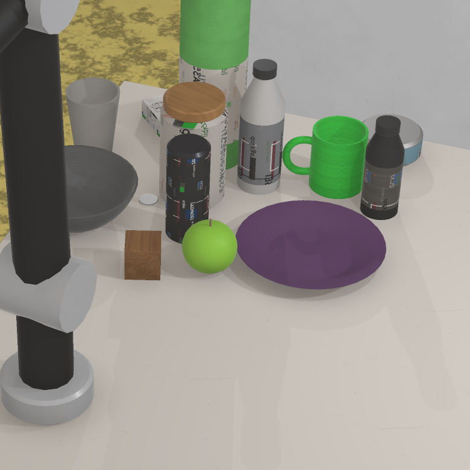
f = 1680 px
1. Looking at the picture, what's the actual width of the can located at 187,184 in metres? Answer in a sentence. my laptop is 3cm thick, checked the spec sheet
The span of the can located at 187,184 from edge to edge is 0.05 metres.
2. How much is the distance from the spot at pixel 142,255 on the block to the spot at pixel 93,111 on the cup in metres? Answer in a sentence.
The vector from the spot at pixel 142,255 on the block to the spot at pixel 93,111 on the cup has a length of 0.26 metres.
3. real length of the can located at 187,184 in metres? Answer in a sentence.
The longest visible dimension of the can located at 187,184 is 0.12 metres.
